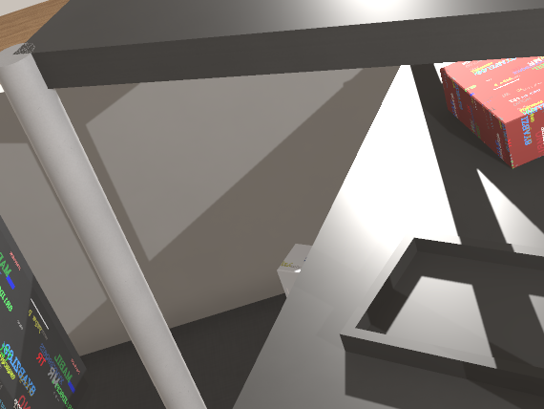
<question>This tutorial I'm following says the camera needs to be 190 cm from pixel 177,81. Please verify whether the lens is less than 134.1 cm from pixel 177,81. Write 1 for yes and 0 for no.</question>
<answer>1</answer>
